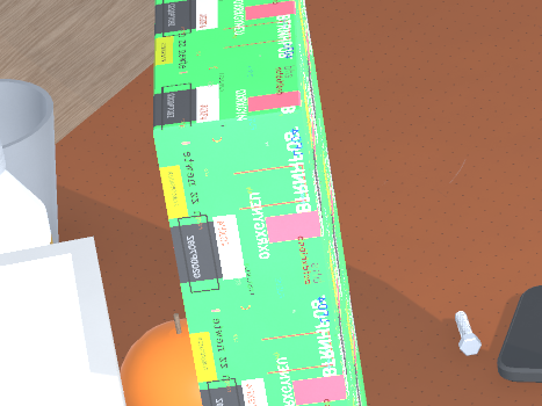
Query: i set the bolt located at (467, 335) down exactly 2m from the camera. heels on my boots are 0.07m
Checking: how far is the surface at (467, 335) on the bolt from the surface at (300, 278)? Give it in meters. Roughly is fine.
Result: I get 0.4m.
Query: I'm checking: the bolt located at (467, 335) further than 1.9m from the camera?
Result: Yes
